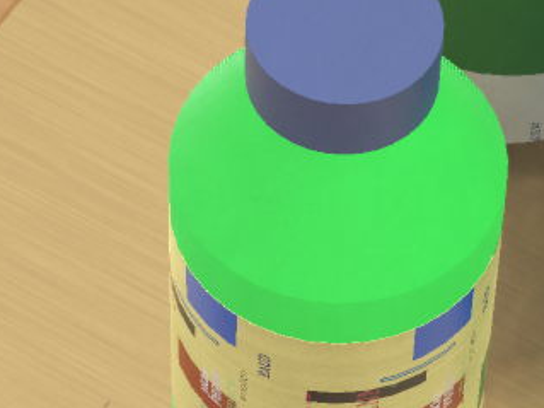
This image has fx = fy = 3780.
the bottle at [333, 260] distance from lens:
58 centimeters.
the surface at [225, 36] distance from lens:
71.4 centimeters.
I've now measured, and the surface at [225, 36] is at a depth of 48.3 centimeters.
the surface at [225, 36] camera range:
48.3 centimeters.
